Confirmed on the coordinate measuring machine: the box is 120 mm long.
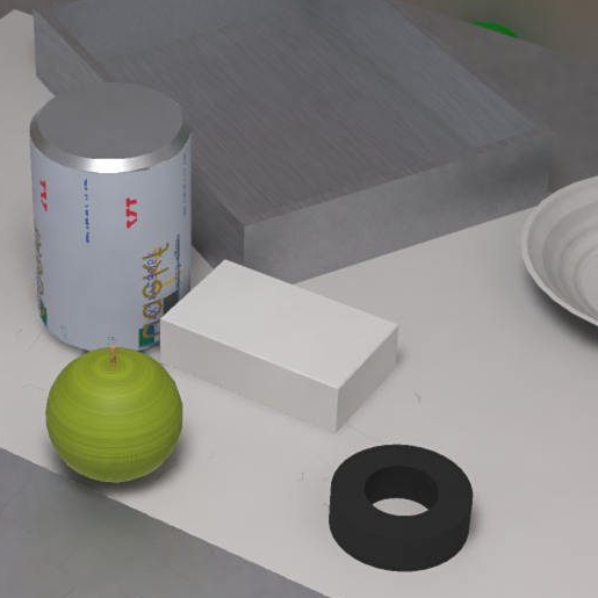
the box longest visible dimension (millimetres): 120
